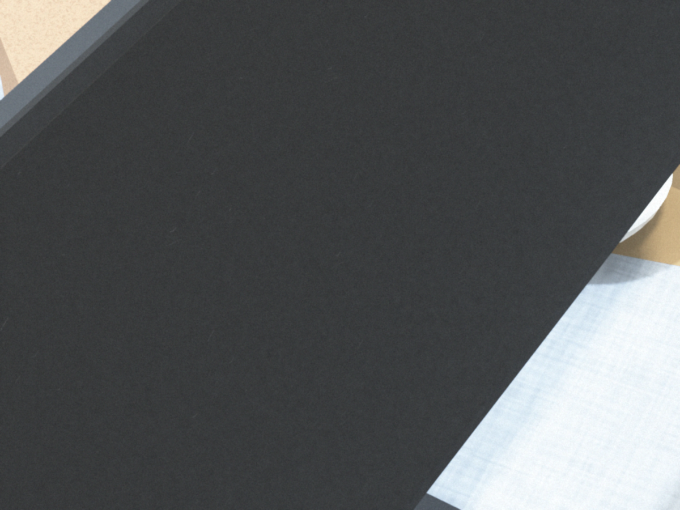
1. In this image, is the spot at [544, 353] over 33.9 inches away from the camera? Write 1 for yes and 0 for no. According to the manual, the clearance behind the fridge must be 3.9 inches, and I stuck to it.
1.
